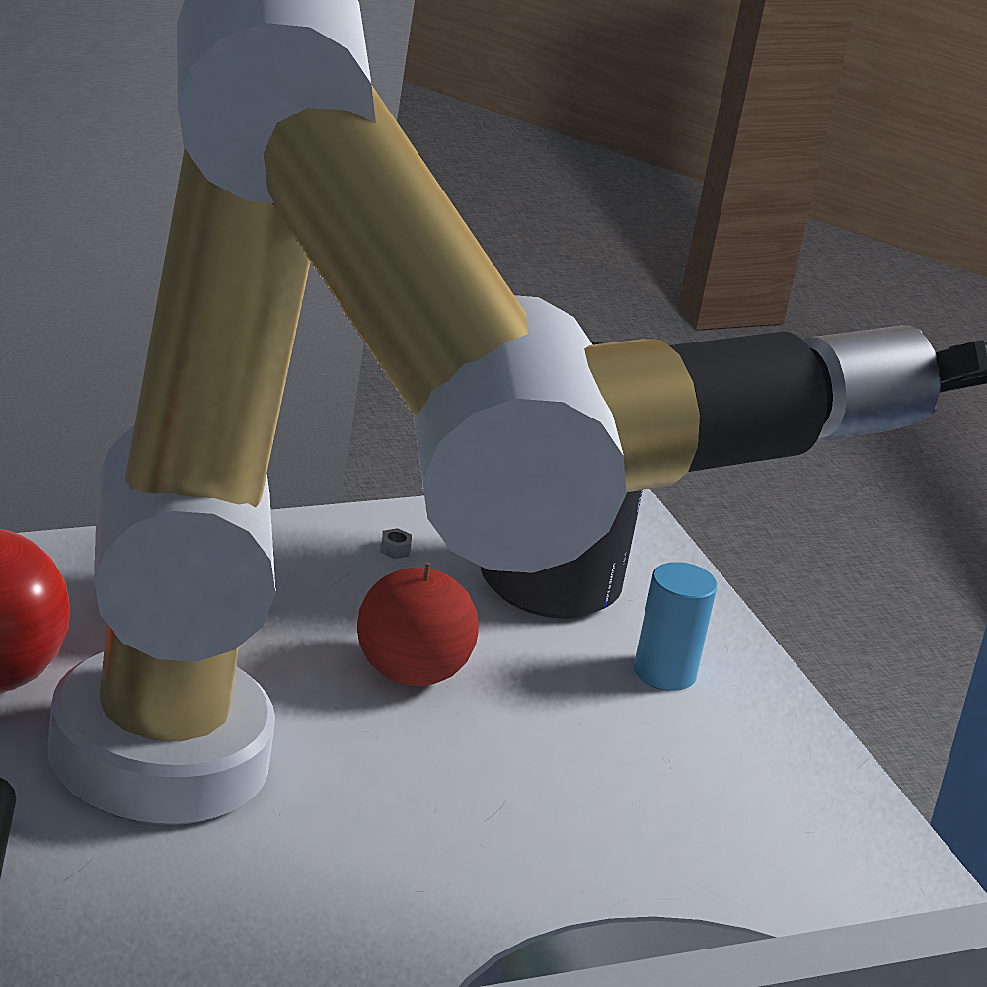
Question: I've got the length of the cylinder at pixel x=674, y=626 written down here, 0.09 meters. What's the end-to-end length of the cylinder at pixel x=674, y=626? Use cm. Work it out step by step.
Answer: Actual size = 9.0 cm (as stated)
No estimate is needed, so the answer is 9.0 cm.
